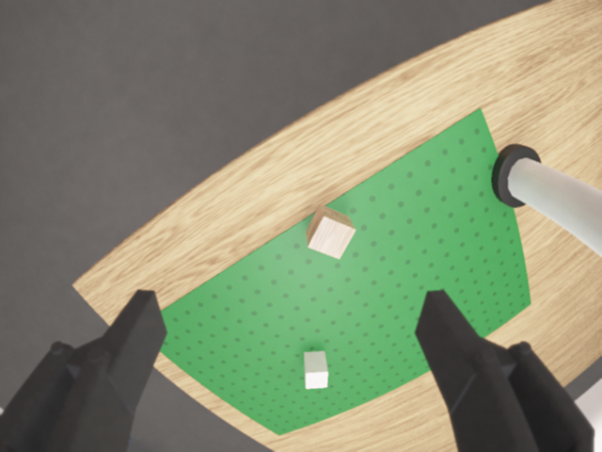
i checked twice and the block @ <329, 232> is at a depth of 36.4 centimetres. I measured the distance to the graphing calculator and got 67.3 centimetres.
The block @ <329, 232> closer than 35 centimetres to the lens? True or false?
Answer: False
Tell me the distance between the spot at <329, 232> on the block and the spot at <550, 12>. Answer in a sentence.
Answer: I get 50.3 centimetres.
